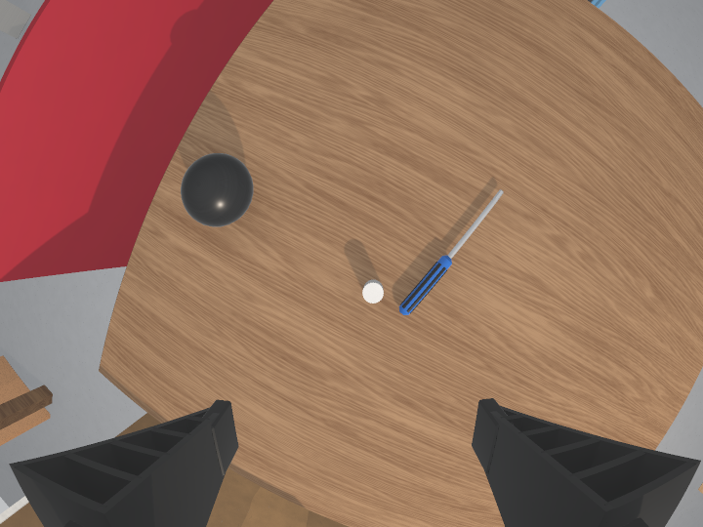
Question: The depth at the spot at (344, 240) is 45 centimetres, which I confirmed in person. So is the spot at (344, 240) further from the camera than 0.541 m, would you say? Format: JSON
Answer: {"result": false}

